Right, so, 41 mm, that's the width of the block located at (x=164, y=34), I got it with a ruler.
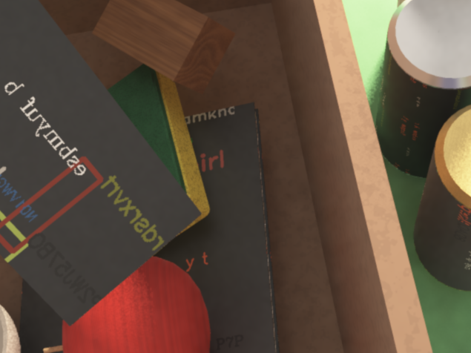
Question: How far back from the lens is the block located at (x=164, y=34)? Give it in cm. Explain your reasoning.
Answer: True size = 4.1 cm (given)
Edge pixels: (146, 65), (180, 3)
Size in the image = sqrt((180 - 146)**2 + (65 - 3)**2) = 71 px
Focal length ~ 930 px
Distance = focal length * true size / size in the image = 930 * 4.1 / 71 = 53.7 cm
